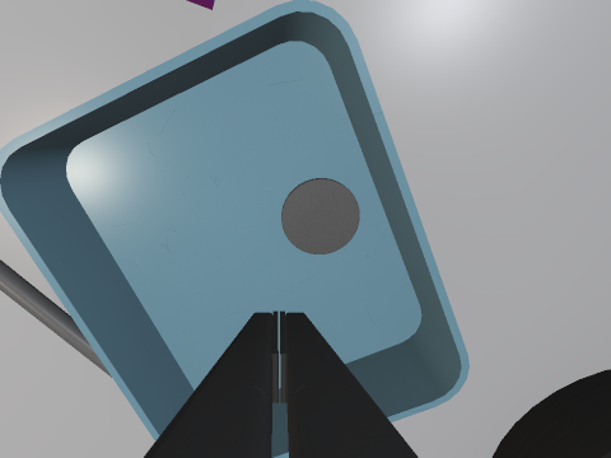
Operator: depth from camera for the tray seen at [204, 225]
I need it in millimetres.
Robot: 109
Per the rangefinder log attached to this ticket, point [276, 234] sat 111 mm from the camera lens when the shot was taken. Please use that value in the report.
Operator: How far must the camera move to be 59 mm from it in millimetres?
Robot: 52
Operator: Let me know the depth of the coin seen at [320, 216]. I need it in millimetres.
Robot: 108
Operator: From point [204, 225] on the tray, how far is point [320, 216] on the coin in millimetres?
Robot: 35
